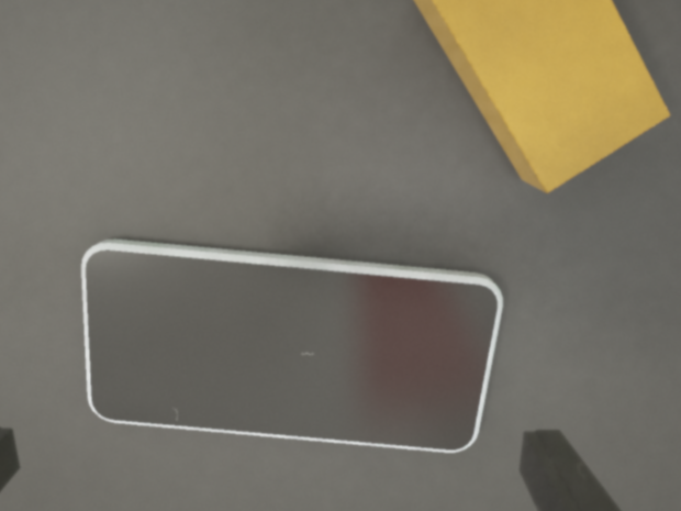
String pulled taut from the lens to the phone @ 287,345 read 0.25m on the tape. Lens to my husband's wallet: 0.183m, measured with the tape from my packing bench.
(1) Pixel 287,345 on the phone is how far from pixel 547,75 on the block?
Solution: Approximately 0.153m.
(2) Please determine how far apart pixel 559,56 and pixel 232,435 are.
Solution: Approximately 0.223m.
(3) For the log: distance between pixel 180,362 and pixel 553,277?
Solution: Approximately 0.174m.
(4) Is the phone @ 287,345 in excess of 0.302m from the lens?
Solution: No.
